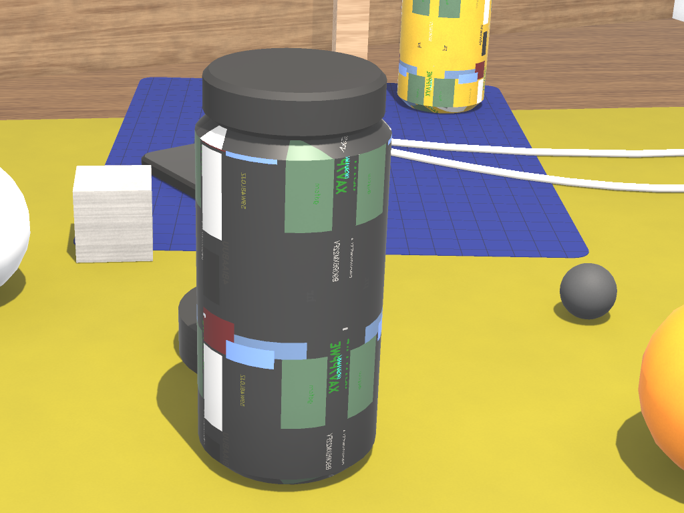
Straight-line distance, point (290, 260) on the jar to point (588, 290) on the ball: 19.9 cm.
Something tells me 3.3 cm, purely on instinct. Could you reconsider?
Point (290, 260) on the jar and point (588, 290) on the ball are 19.9 cm apart.
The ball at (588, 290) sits 54.8 cm from the camera.
